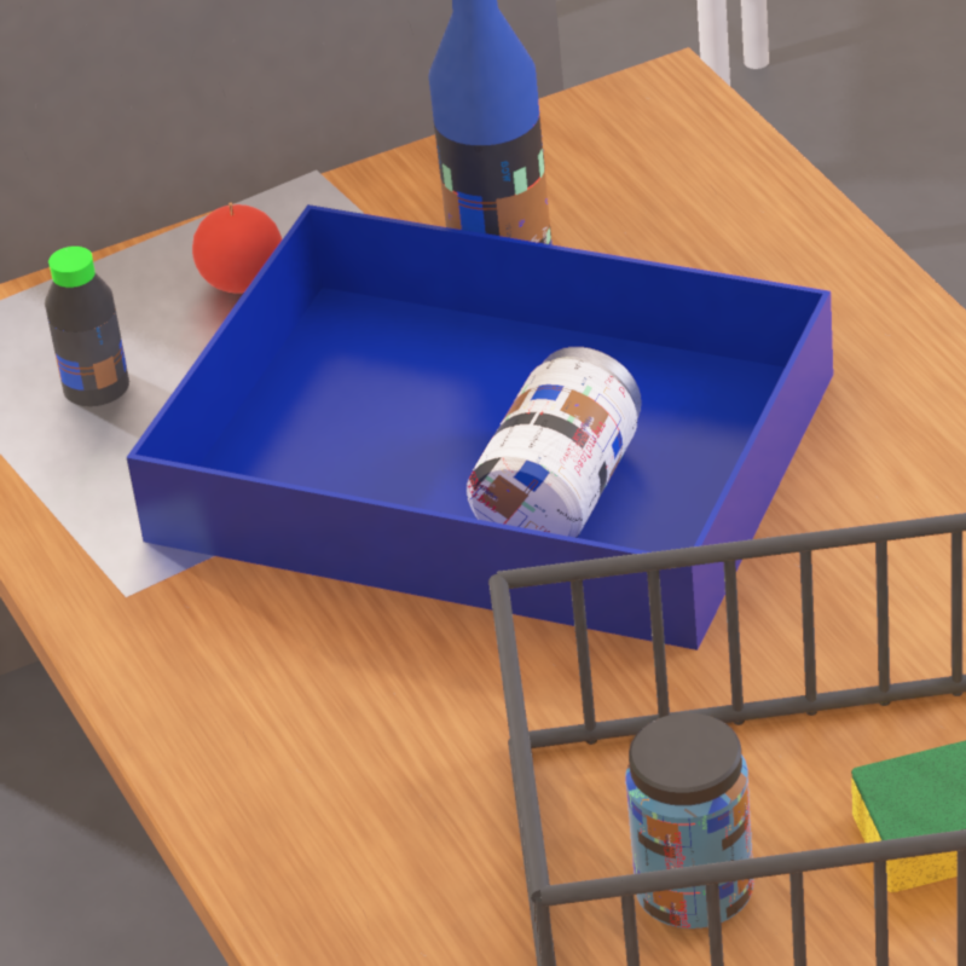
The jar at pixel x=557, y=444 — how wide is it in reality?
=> Roughly 0.08 metres
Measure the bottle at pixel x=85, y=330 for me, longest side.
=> Roughly 0.12 metres
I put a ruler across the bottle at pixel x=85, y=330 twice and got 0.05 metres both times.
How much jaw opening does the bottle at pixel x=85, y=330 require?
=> 0.05 metres
